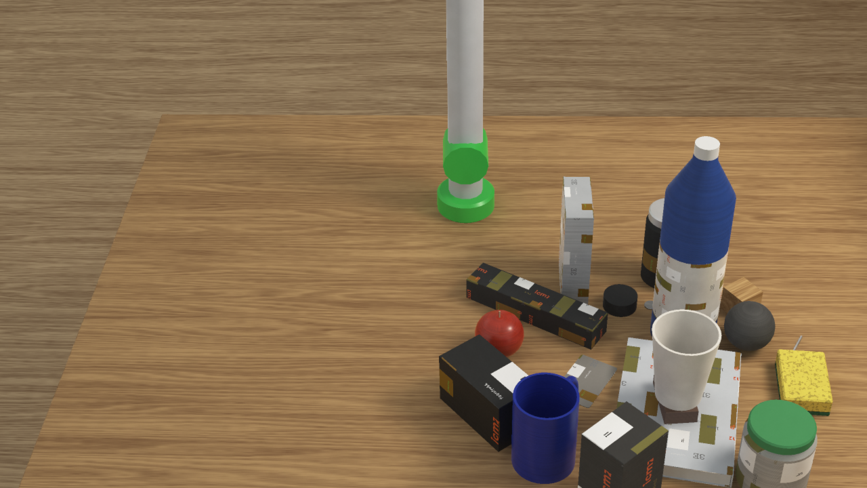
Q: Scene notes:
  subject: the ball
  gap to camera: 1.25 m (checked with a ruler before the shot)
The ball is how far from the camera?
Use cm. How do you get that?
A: Distance from the camera = 125.0 cm, as given
So the depth is 125.0 cm.
